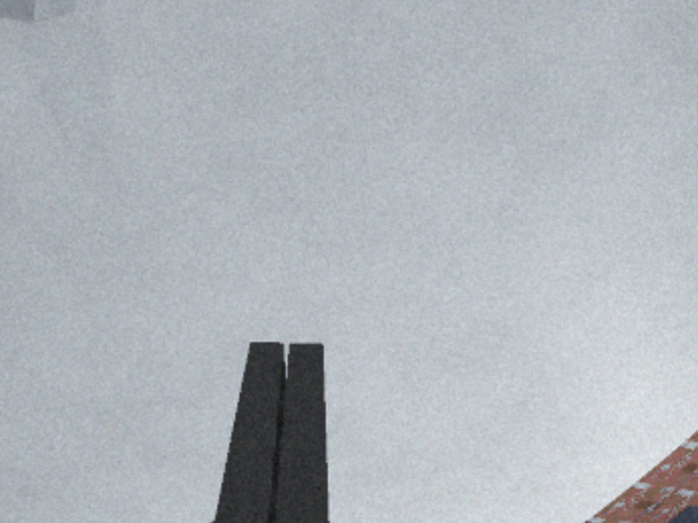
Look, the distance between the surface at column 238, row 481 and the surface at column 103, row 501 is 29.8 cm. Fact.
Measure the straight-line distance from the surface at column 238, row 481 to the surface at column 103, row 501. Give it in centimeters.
29.8 cm

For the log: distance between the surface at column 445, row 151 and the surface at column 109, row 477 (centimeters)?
about 24.3 cm

